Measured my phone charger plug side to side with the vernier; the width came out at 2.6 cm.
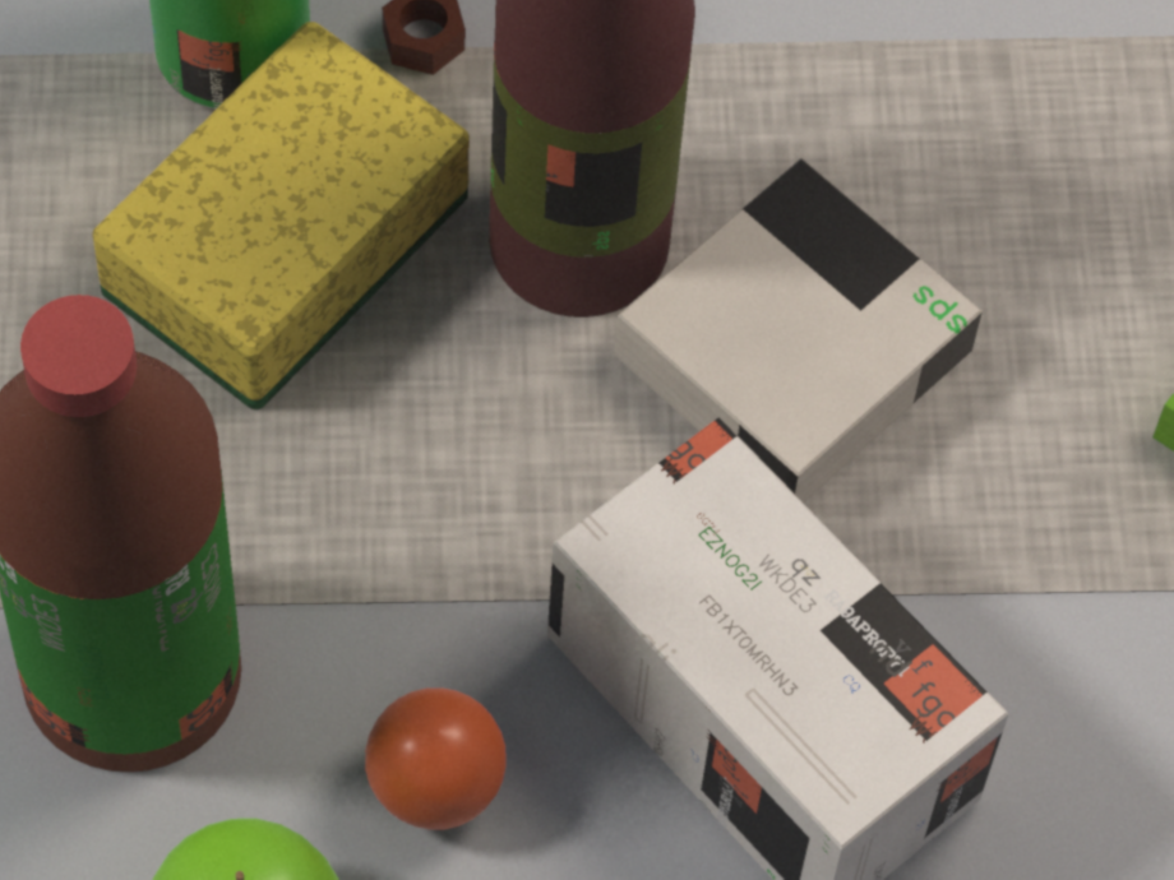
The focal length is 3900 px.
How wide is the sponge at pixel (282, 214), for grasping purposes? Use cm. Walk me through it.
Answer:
Depth ≈ 126.6 cm
Edge pixels: (197, 127), (370, 297)
Apparent span = √((370 - 197)² + (297 - 127)²) = 243 px
True span = depth × apparent span / focal length = 126.6 × 243 / 3900 = 7.9 cm
